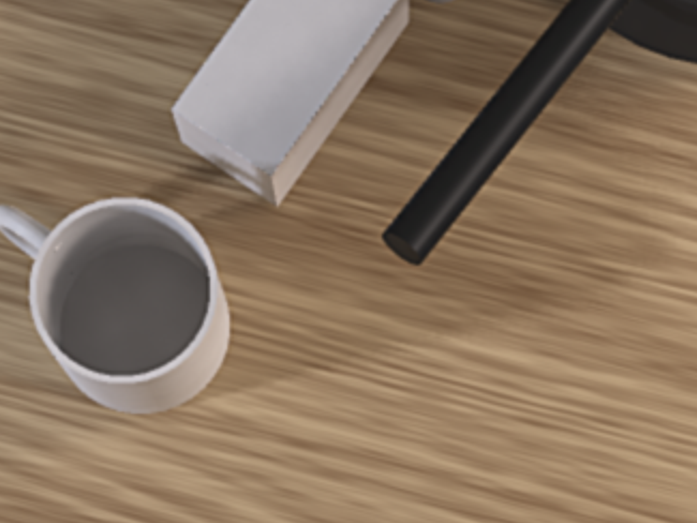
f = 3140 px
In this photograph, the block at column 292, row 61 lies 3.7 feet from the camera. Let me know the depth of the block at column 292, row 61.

3.7 feet

